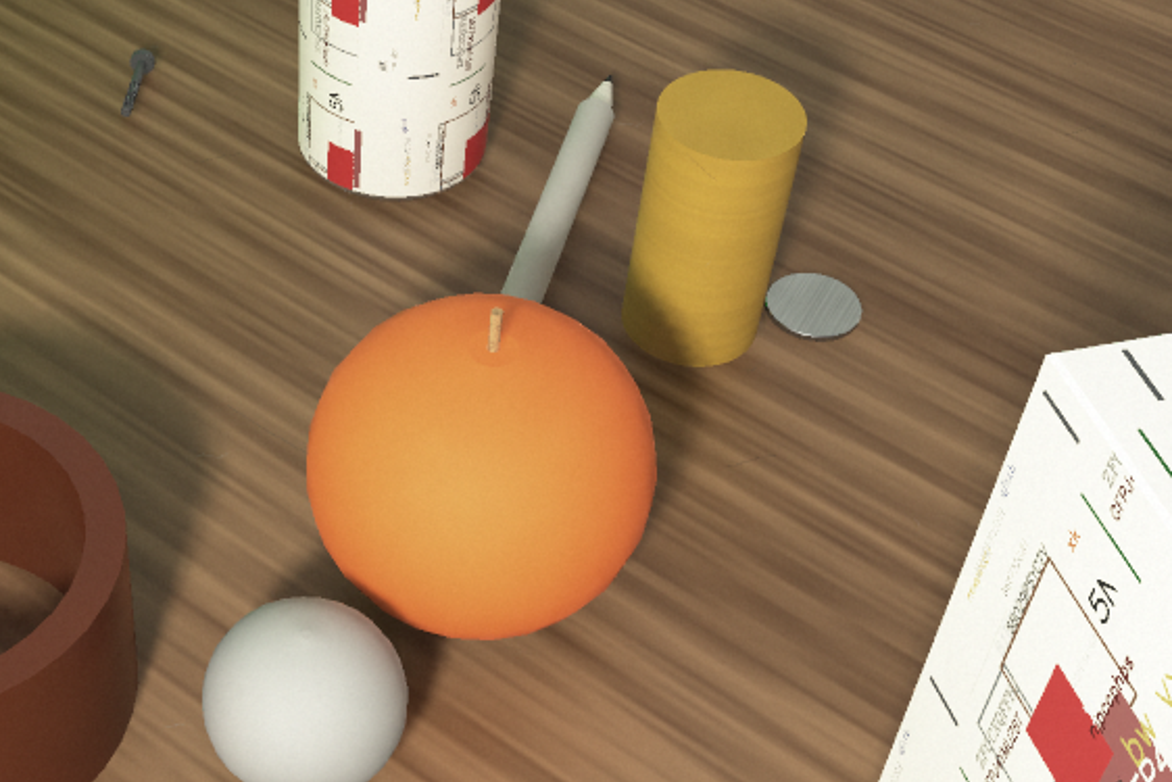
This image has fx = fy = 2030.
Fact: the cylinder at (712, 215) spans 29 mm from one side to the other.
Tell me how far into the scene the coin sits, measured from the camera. 452 mm from the camera.
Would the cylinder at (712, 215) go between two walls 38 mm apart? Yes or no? Yes.
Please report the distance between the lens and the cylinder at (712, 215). The depth is 410 mm.
